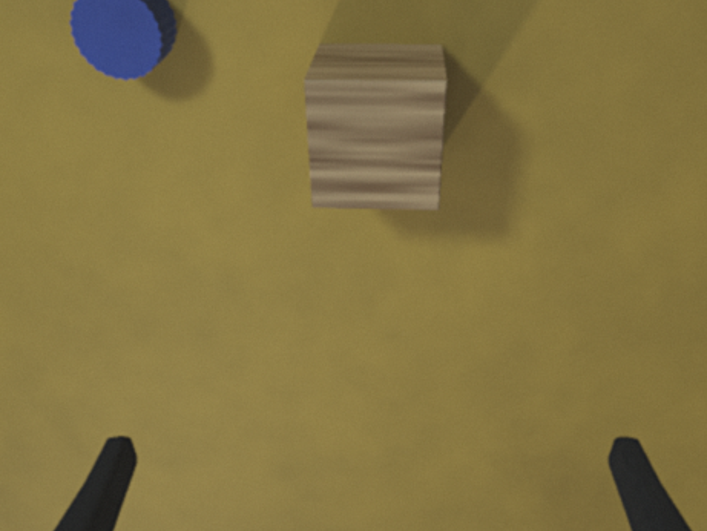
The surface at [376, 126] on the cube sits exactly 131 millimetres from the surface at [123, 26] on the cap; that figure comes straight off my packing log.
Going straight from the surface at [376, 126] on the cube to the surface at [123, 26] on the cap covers 131 millimetres.
